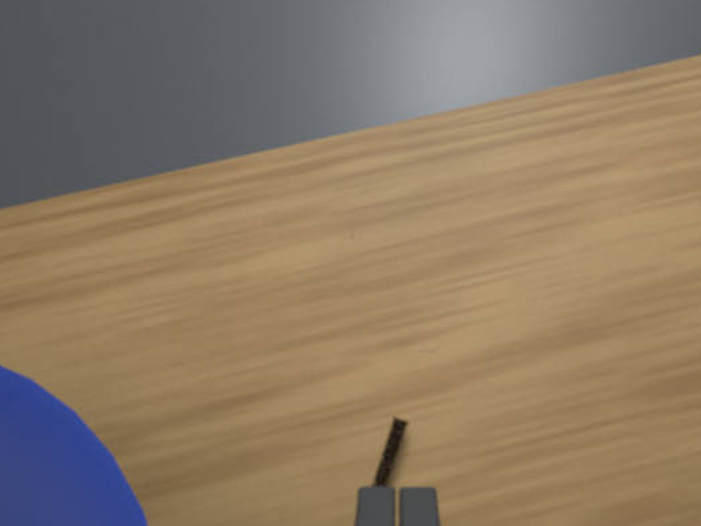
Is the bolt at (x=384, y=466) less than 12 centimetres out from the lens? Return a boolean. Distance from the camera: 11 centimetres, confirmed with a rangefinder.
true
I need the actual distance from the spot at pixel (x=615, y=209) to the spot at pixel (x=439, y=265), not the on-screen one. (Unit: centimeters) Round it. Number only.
5
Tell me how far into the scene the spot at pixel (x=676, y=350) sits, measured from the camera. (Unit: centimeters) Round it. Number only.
12
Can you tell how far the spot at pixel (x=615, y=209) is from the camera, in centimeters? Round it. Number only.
13
